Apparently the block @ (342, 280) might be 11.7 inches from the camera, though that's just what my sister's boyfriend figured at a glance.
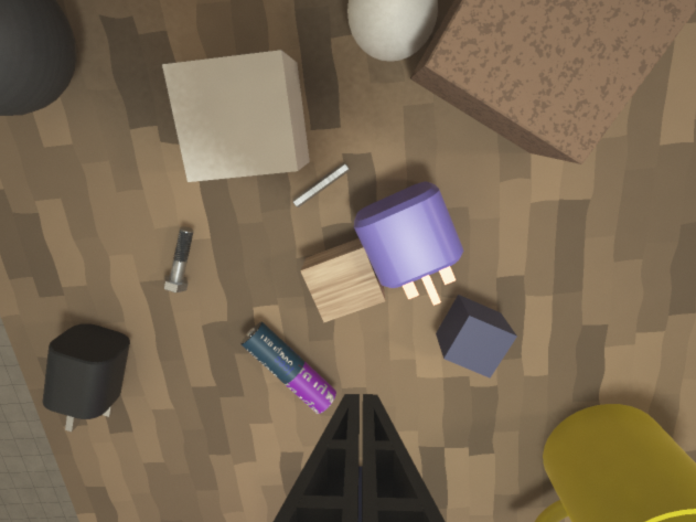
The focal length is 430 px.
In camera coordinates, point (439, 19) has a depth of 8.2 inches.
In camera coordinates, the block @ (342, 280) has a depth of 9.1 inches.
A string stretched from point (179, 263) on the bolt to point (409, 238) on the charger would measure 5.2 inches.
